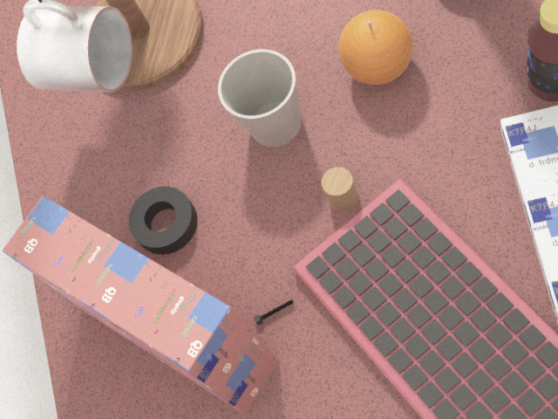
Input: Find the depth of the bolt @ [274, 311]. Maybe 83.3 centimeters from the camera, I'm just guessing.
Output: About 84.3 centimeters.
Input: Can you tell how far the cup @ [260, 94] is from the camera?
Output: Close to 92.3 centimeters.
